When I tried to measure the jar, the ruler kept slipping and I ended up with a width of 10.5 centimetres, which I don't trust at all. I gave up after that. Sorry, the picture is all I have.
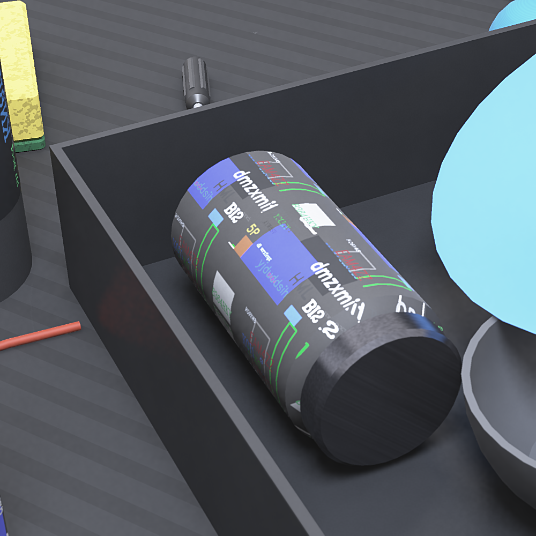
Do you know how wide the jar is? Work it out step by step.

Depth ~ 57.7 cm
Opposite edges: (251, 364), (377, 249)
Apparent size = sqrt((377 - 251)**2 + (364 - 249)**2) = 171 px
Focal length ~ 1480 px
Actual size = depth * apparent size / focal length = 57.7 * 171 / 1480 = 6.7 cm
